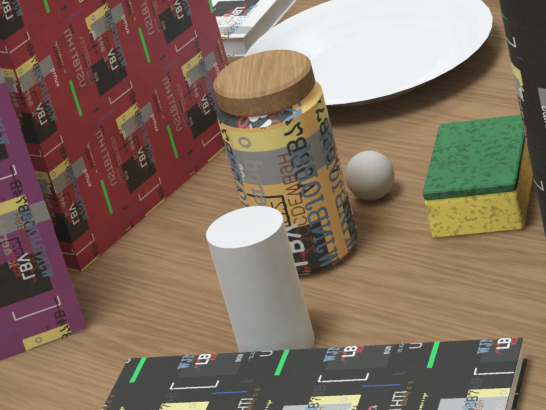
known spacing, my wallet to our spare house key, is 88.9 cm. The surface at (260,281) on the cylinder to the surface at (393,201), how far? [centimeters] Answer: 18.4 cm
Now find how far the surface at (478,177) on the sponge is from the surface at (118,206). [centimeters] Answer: 24.6 cm
